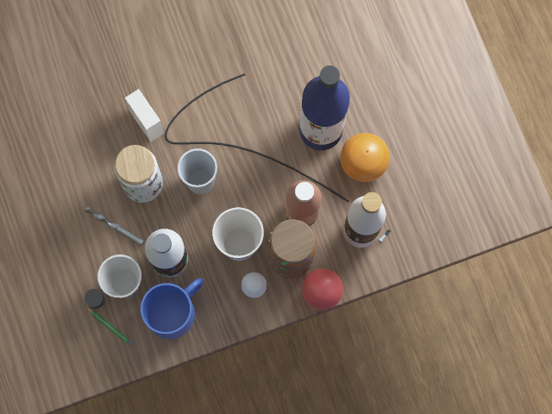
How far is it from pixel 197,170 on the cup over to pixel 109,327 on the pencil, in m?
0.31 m

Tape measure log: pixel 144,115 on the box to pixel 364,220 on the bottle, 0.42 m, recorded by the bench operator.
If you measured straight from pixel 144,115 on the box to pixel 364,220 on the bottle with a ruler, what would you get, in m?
0.42 m

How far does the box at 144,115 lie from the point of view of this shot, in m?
2.02 m

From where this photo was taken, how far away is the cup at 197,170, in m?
2.08 m

